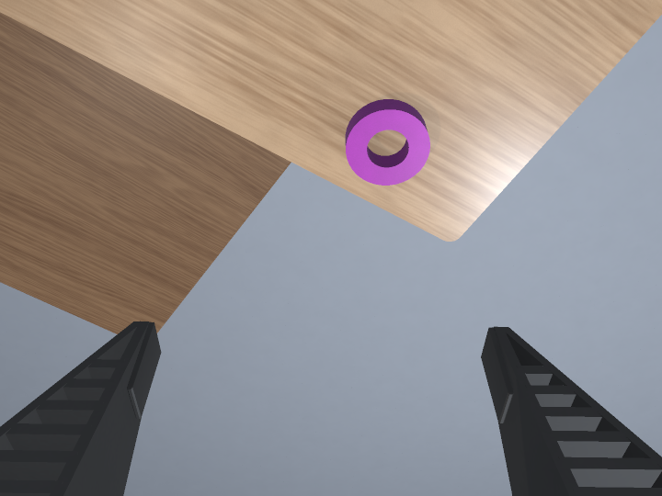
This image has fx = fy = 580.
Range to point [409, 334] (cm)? 185.7
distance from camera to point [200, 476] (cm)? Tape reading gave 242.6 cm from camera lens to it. 242.6
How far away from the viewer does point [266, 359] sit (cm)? 199.2
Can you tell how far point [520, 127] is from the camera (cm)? 46.8
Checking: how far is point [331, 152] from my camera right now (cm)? 48.2
